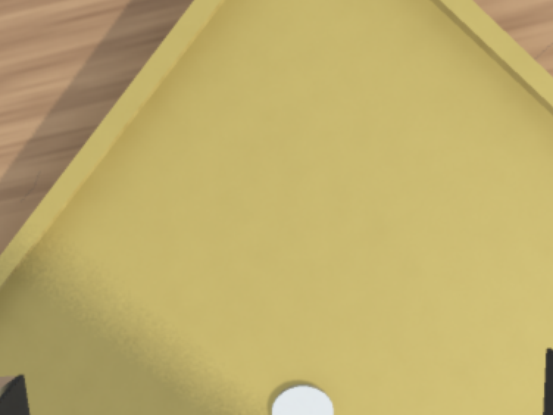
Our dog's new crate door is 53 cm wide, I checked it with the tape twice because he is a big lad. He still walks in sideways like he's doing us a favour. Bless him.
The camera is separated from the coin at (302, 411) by 22 cm.
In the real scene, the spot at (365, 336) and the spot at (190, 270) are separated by 7 cm, point to point.
